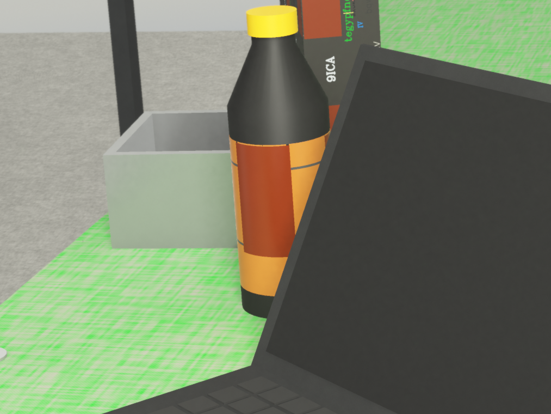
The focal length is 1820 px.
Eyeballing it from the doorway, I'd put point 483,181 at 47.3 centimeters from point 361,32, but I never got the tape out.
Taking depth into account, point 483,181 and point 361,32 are 46.4 centimeters apart.
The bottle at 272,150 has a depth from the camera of 106.7 centimeters.
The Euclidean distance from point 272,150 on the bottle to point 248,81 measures 4.3 centimeters.
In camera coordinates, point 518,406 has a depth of 84.5 centimeters.
